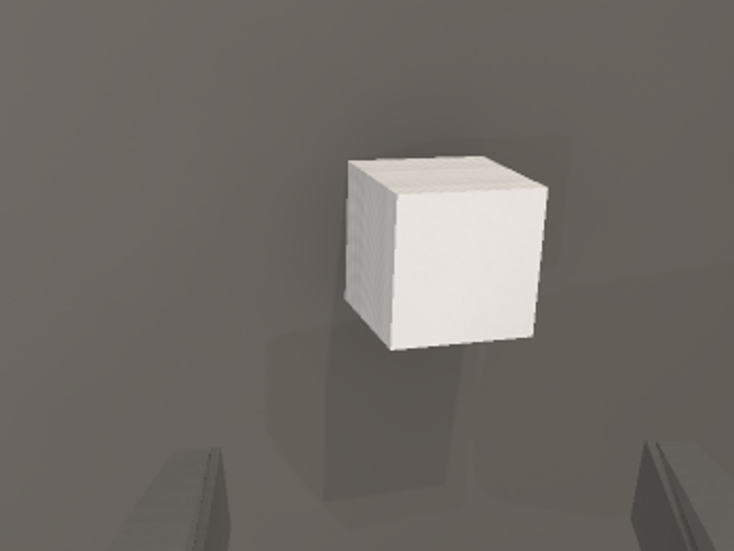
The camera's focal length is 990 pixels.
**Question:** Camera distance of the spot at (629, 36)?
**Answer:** 18.3 centimeters

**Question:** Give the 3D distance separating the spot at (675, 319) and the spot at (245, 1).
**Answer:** 10.9 centimeters

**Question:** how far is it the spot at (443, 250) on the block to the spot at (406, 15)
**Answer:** 4.2 centimeters

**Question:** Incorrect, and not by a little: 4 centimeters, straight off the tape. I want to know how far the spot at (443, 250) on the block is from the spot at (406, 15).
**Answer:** 4 centimeters

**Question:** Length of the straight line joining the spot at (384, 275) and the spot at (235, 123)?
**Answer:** 3.4 centimeters

